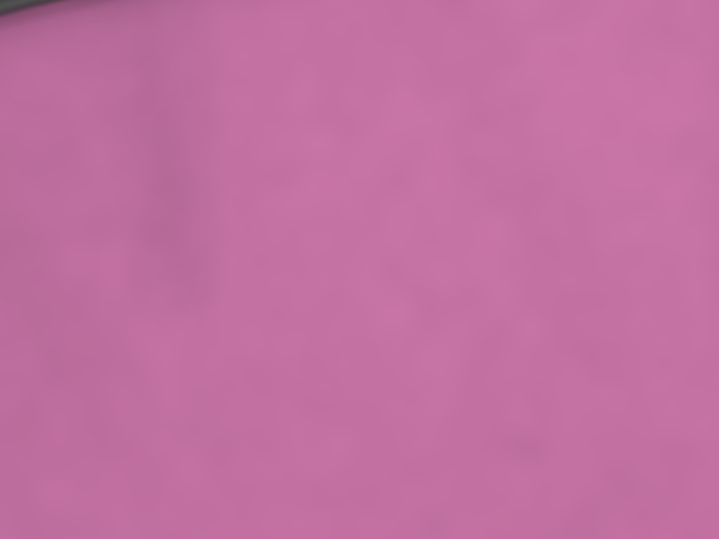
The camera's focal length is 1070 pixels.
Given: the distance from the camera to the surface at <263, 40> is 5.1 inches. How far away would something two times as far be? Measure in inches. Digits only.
10.2

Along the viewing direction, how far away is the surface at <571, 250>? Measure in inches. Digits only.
5.2

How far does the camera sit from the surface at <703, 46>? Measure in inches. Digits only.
5

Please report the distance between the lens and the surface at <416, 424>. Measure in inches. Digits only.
5.3

